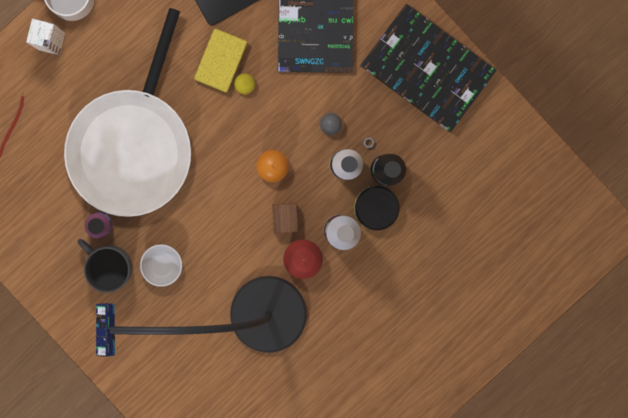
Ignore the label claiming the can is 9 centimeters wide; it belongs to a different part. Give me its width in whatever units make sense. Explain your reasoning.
Distance ≈ 336.3 cm
Edge pixels: (354, 208), (399, 208)
Apparent size = 399 - 354 = 45 px
Focal length ≈ 1770 px
Physical size = distance · apparent size / focal length = 336.3 · 45 / 1770 = 8.6 cm
